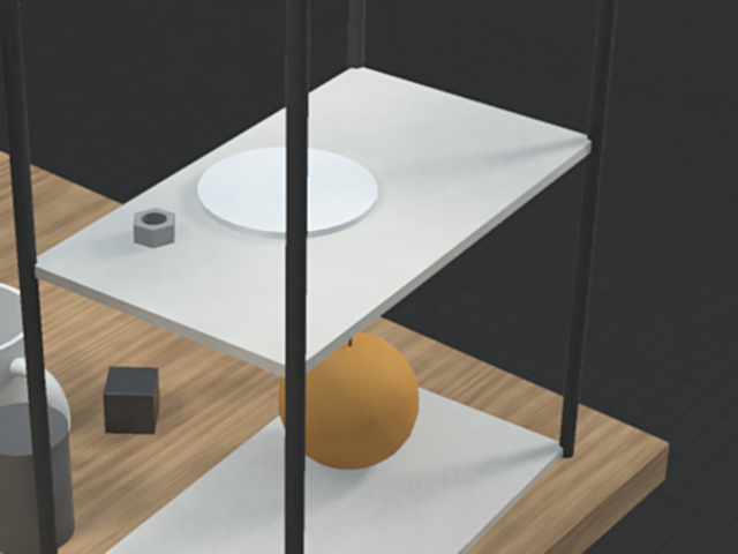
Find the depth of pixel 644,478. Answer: Approx. 114 cm.
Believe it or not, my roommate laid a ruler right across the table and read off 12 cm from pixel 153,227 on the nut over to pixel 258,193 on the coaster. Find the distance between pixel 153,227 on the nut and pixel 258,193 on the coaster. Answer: 12 cm.
